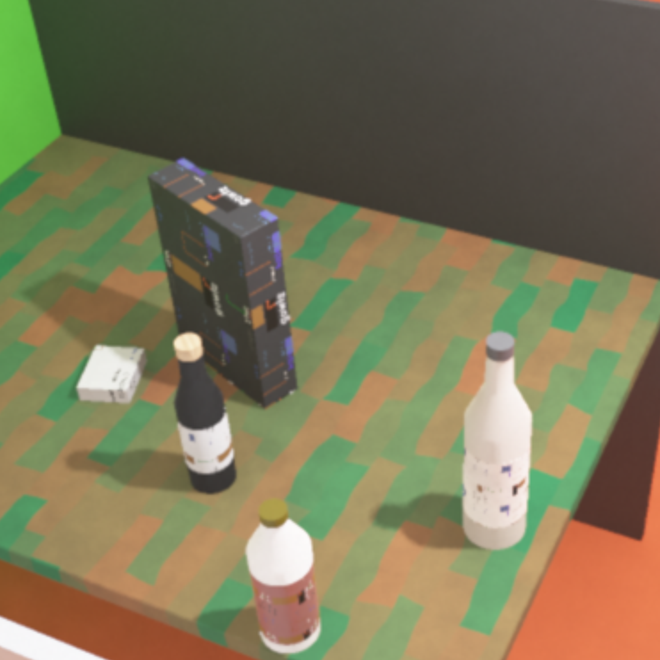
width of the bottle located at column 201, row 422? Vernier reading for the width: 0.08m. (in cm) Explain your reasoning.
True span ≈ 8.0 cm (given)
There's nothing to calculate: the width is 8.0 cm.
